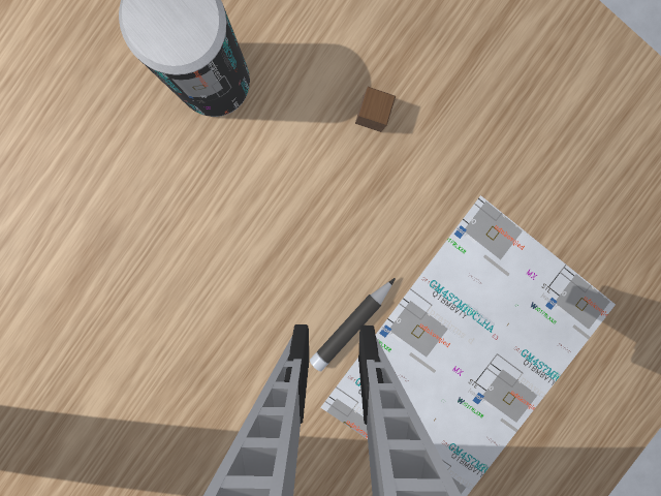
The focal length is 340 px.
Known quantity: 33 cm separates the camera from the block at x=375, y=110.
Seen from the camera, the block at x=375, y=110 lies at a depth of 33 cm.
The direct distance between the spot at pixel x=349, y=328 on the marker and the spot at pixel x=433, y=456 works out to 28 cm.
